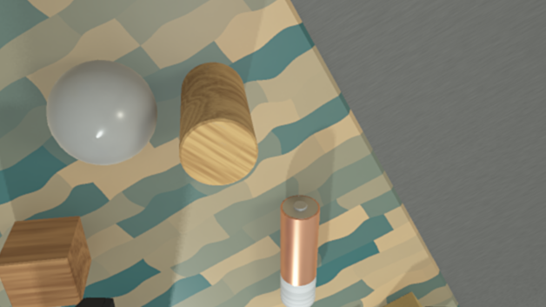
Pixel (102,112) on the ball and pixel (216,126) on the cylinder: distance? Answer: approx 4.4 centimetres
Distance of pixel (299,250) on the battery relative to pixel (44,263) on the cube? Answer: Approximately 12.5 centimetres.
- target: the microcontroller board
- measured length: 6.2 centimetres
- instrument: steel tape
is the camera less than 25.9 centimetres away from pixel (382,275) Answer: No.
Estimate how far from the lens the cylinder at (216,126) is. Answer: The cylinder at (216,126) sits about 16.8 centimetres away.
